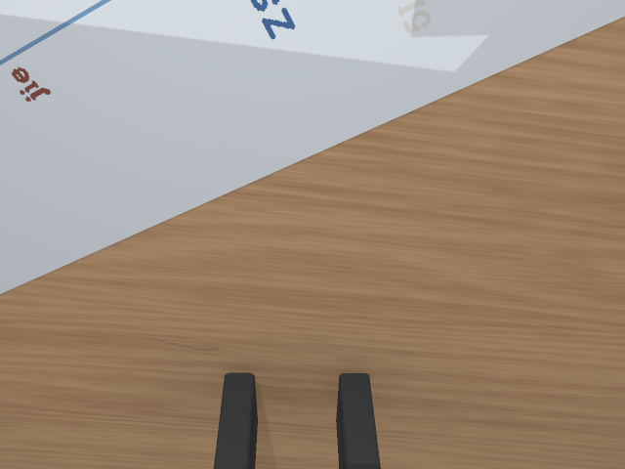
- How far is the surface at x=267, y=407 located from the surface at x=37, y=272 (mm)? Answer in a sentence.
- The distance from the surface at x=267, y=407 to the surface at x=37, y=272 is 60 mm.
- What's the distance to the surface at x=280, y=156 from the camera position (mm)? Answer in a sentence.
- The camera sees the surface at x=280, y=156 at a depth of 94 mm.
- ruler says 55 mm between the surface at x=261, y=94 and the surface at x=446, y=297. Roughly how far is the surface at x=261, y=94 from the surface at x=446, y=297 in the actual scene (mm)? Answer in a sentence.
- A string stretched from the surface at x=261, y=94 to the surface at x=446, y=297 would measure 55 mm.
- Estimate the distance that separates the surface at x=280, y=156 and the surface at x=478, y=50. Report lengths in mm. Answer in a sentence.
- Taking depth into account, the surface at x=280, y=156 and the surface at x=478, y=50 are 33 mm apart.
